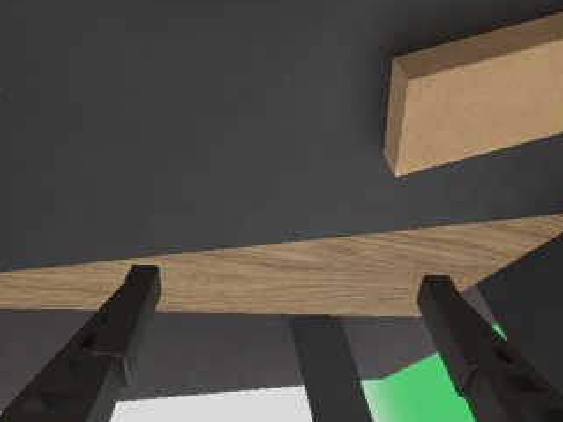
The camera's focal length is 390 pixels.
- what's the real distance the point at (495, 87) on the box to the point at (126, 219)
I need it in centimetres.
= 24.6
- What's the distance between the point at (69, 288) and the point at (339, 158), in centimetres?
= 25.1
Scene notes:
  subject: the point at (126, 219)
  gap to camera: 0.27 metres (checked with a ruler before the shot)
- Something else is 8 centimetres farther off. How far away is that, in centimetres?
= 35
